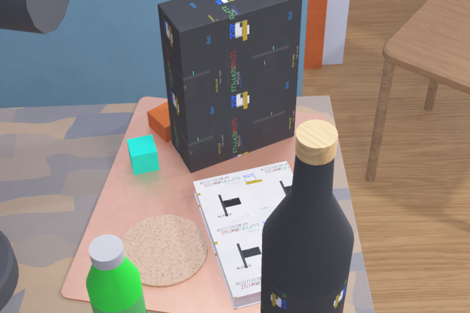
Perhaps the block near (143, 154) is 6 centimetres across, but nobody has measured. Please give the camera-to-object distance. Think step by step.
True span ≈ 3.4 cm
Edge pixels: (129, 157), (157, 152)
Span in the image = √((157 − 129)² + (157 − 152)²) = 28 px
Focal length ≈ 730 px
Depth = focal length × true span ÷ span in the image = 730 × 3.4 ÷ 28 = 88.6 cm
